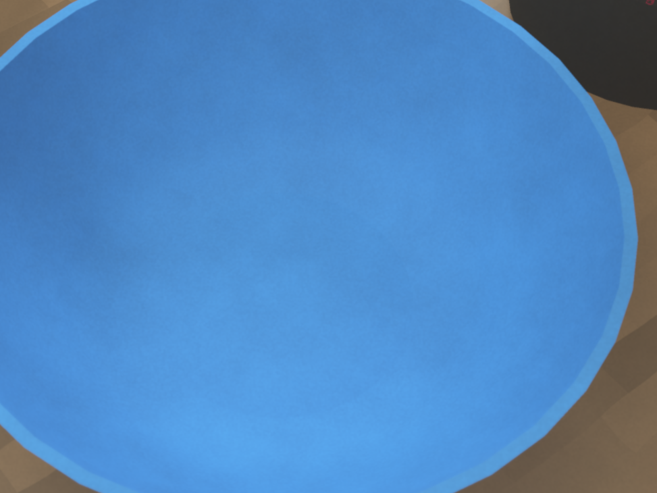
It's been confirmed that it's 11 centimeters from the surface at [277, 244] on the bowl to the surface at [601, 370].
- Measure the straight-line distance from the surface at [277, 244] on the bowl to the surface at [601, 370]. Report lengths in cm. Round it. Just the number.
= 11
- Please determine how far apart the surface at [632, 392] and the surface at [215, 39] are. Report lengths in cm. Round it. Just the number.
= 18
